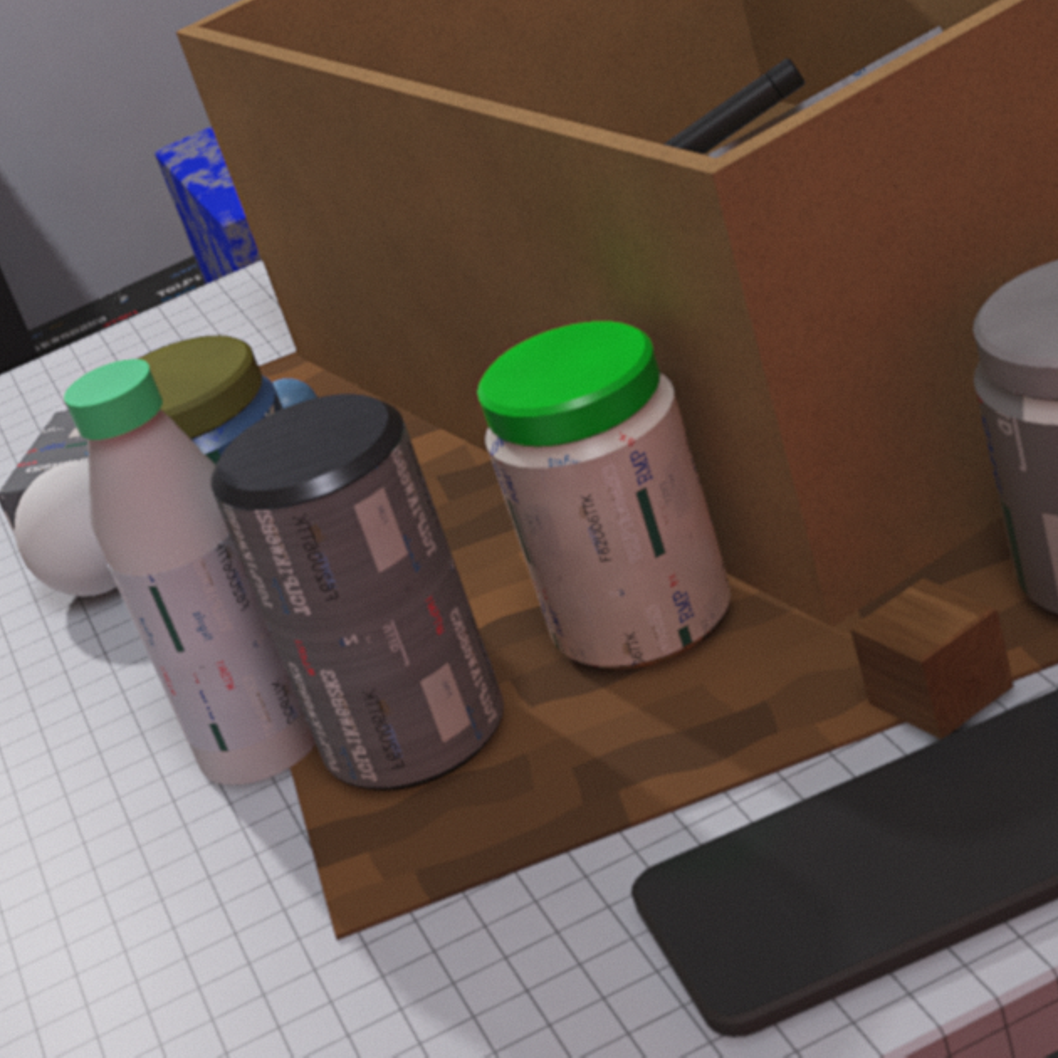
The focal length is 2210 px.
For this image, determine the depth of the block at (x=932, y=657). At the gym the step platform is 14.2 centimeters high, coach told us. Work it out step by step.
True size ~ 4.9 cm
Edges: (870, 701), (996, 614)
Size in pixels = sqrt((996 - 870)**2 + (701 - 614)**2) = 153 px
Distance = focal length * true size / size in pixels = 2210 * 4.9 / 153 = 70.8 cm
